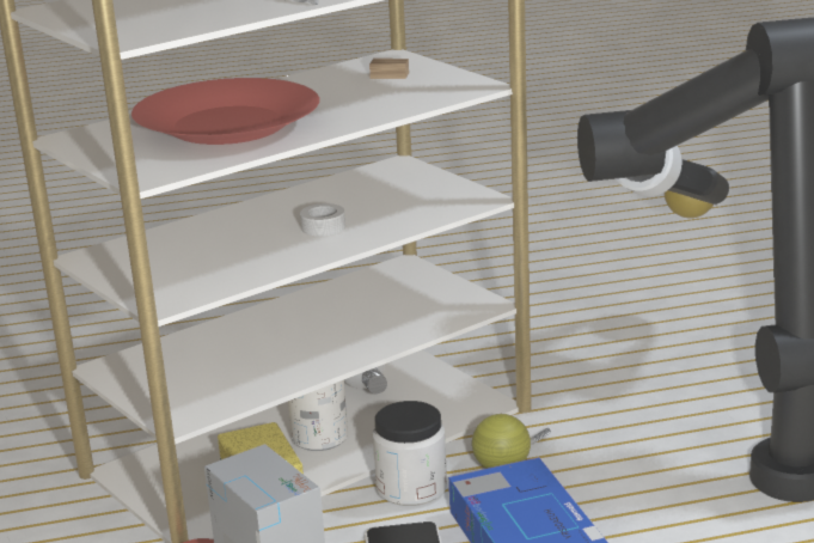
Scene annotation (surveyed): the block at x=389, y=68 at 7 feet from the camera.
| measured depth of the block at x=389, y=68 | 7 feet. |
